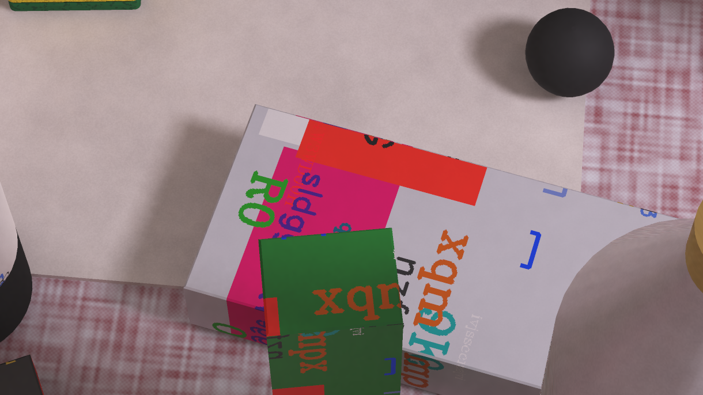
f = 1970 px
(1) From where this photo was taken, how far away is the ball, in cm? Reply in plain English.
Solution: It's 83.8 cm away.
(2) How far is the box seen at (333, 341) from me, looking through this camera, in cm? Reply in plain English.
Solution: 62.5 cm or so.
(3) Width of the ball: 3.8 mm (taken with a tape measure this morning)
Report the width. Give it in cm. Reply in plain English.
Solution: About 3.8 cm, going by the photo. Is 3.8 mm a typo?
